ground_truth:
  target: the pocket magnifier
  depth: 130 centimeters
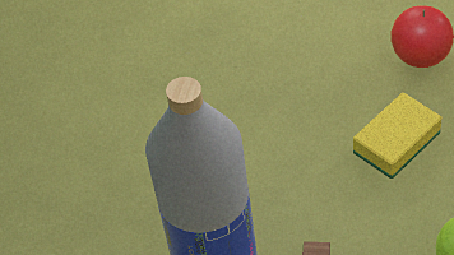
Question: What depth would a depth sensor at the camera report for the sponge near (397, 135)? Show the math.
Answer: True size ≈ 6.6 cm
Edge pixels: (378, 115), (416, 154)
Apparent size = √((416 − 378)² + (154 − 115)²) = 54 px
Focal length ≈ 1140 px
Distance = focal length × true size / apparent size = 1140 × 6.6 / 54 = 139.3 cm
